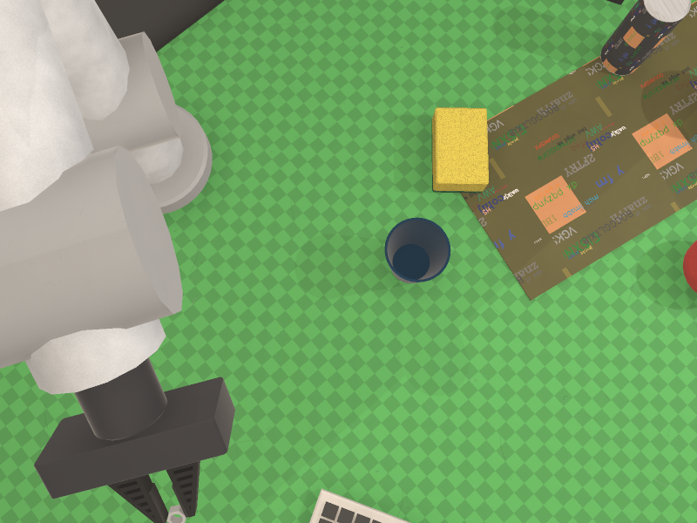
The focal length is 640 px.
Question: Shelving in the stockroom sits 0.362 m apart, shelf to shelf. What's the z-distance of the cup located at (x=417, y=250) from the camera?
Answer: The camera is 0.8 m from the cup located at (x=417, y=250).

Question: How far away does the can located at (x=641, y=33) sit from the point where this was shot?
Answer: Somewhere near 0.753 m.

